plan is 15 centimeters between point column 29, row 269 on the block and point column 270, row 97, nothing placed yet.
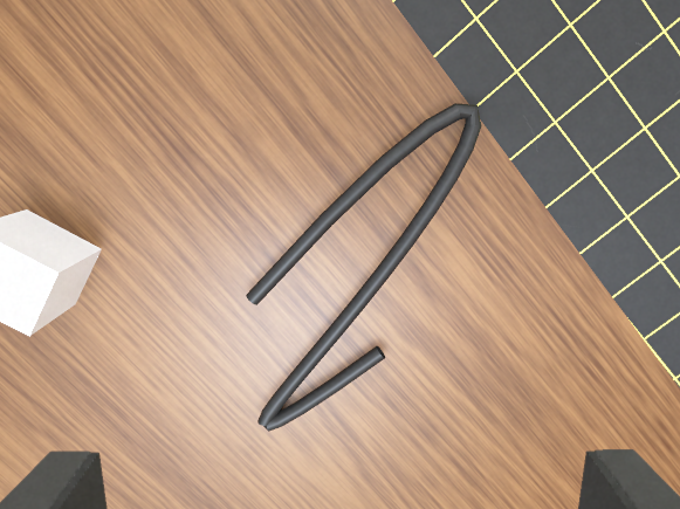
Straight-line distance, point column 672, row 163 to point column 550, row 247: 5.7 centimeters.
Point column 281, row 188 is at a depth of 21.6 centimeters.
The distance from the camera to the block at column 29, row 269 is 19.2 centimeters.
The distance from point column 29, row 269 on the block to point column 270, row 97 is 10.8 centimeters.
